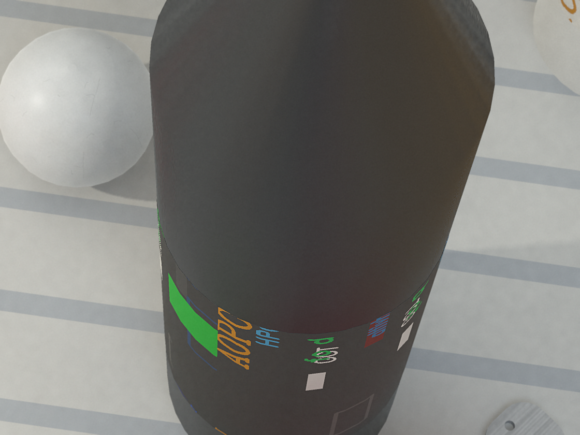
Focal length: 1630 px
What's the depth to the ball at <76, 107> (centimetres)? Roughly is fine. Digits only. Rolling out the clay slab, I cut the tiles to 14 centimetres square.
60
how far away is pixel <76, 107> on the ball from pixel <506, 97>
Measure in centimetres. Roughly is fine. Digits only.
19
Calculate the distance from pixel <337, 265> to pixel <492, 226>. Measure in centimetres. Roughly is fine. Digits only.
24
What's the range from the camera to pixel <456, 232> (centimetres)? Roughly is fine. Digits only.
65
